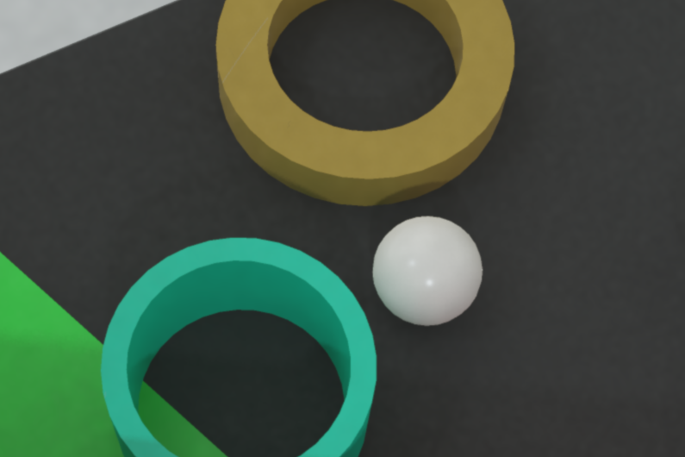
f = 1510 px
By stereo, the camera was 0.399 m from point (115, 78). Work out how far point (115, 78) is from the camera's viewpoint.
0.399 m from the camera.
